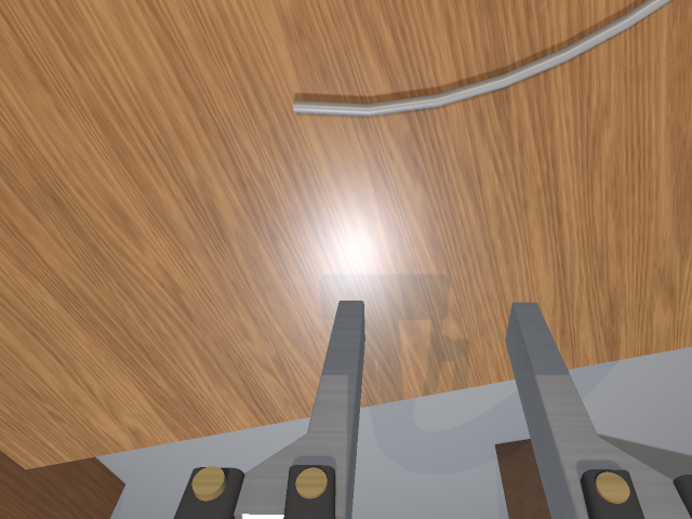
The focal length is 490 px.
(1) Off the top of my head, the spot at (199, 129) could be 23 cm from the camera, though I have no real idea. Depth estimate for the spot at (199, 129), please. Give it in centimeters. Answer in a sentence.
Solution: The scene depth at the spot at (199, 129) is 29.9 cm.
